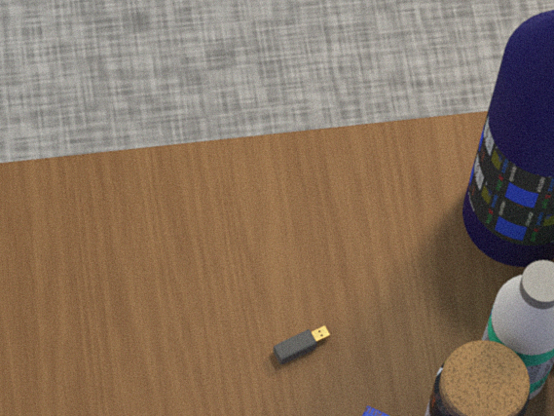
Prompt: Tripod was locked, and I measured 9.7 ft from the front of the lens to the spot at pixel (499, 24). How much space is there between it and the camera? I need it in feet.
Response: 9.7 ft

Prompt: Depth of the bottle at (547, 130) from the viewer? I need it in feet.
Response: 5.6 ft

